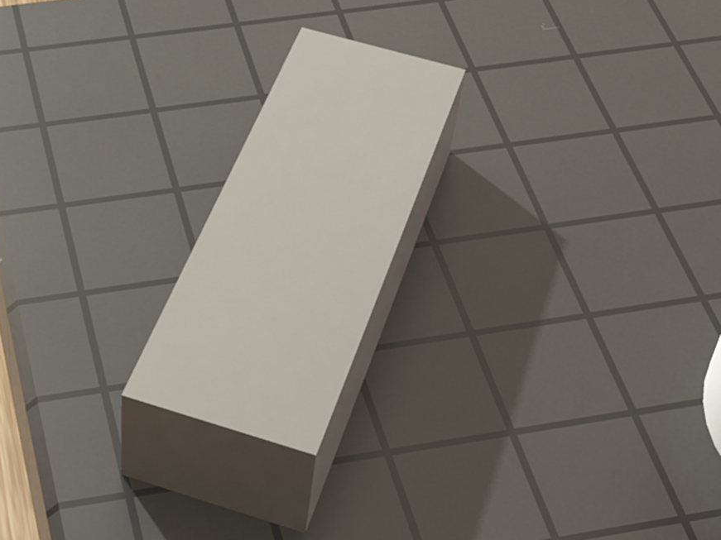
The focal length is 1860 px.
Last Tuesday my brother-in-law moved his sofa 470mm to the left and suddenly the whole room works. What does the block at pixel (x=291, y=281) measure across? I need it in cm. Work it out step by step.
Depth ≈ 30.4 cm
Opposite edges: (199, 236), (390, 309)
Size in pixels = √((390 - 199)² + (309 - 236)²) = 204 px
Real size = depth · size in pixels / focal length = 30.4 · 204 / 1860 = 3.3 cm
